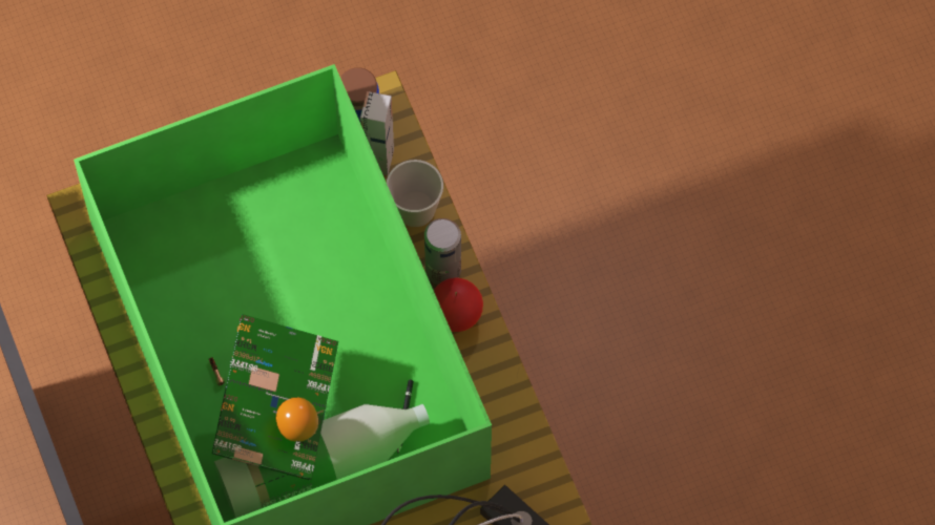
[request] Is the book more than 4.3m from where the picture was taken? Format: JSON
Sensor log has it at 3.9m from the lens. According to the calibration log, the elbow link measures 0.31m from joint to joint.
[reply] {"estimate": false}
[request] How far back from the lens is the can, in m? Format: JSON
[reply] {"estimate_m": 3.95}
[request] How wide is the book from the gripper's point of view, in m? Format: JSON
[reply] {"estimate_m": 0.13}
